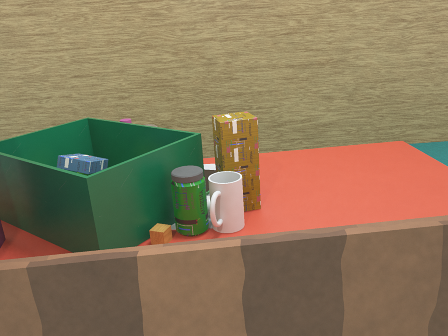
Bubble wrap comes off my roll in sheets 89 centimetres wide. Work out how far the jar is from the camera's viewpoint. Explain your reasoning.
Real size ≈ 13.9 cm
Edge pixels: (186, 165), (193, 235)
Size in pixels = √((193 - 186)² + (235 - 165)²) = 70 px
Focal length ≈ 420 px
Depth = focal length · real size / size in pixels = 420 · 13.9 / 70 = 83.4 cm
